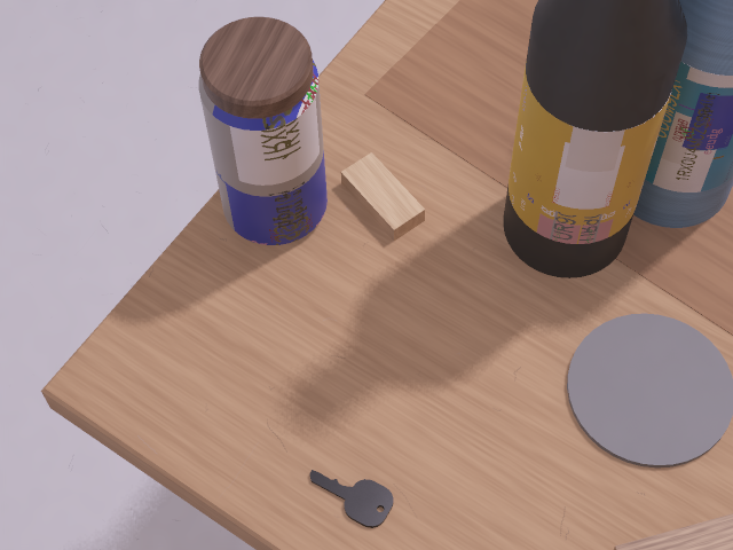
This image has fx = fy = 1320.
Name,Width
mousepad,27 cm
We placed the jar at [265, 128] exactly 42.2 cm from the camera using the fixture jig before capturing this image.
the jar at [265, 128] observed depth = 42.2 cm
